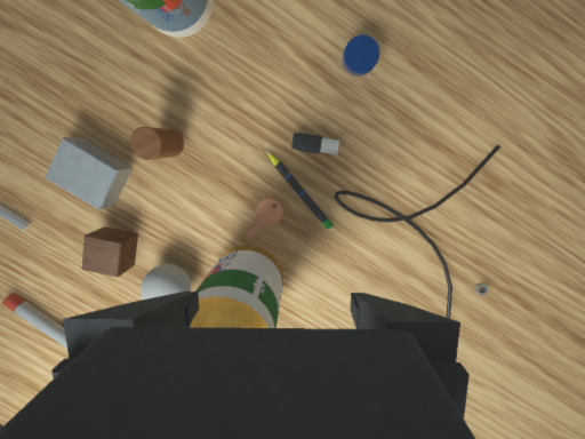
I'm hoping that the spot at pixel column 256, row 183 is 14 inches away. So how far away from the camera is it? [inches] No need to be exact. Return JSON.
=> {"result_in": 12}
